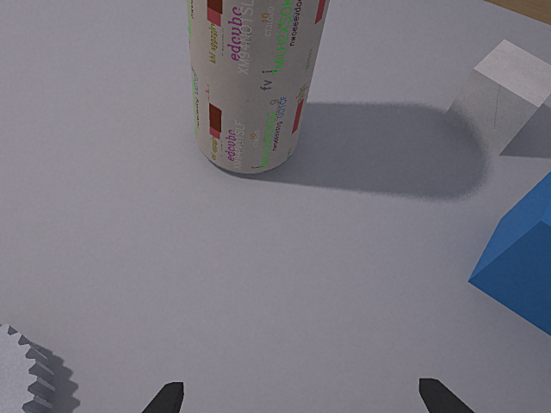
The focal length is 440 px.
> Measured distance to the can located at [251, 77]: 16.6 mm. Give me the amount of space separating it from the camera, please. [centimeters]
About 16.6 centimeters, going by the photo. Is 16.6 mm a typo?
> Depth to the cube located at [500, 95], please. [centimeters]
22.6 centimeters
